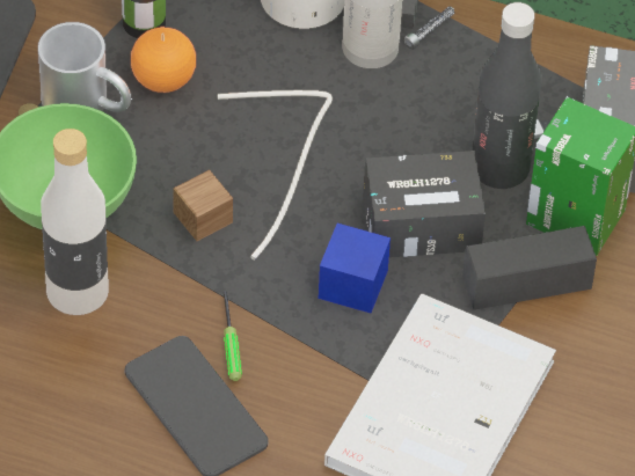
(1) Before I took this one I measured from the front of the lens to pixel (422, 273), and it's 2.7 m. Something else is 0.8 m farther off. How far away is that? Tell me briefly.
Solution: Going by the figure you gave, it's 3.5 m.
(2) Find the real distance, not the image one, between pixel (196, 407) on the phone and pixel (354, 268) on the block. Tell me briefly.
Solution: 0.18 m
